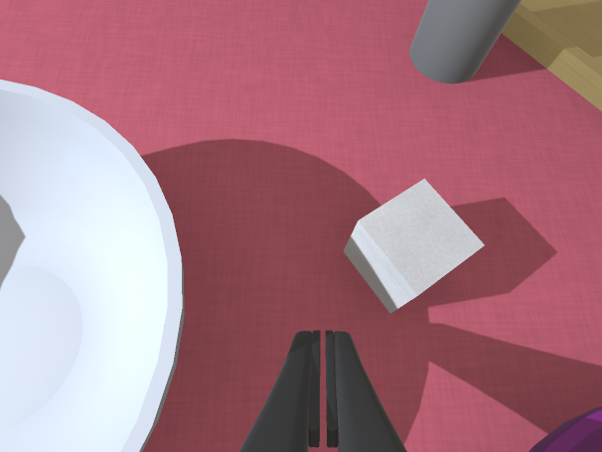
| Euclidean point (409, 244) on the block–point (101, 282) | 3.7 inches |
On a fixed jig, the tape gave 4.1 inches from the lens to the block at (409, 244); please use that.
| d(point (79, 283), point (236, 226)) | 2 inches |
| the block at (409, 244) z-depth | 4.1 inches |
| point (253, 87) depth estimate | 6.2 inches |
